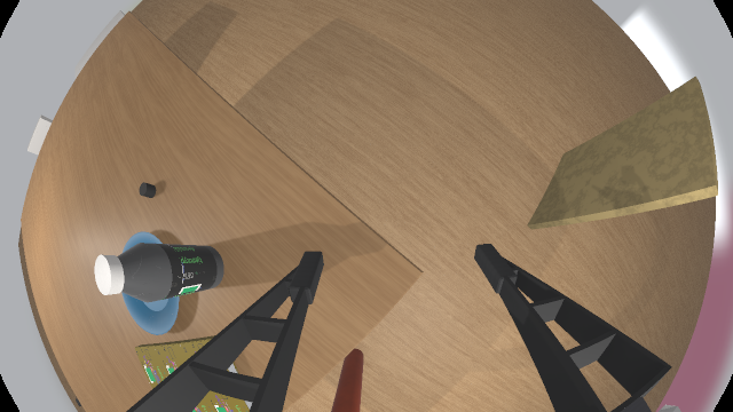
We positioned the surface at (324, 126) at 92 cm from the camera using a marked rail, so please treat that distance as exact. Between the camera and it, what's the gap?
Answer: 92 cm
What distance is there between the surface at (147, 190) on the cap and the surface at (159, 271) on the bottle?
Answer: around 13.7 cm
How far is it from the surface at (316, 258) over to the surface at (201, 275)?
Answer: around 14.4 cm
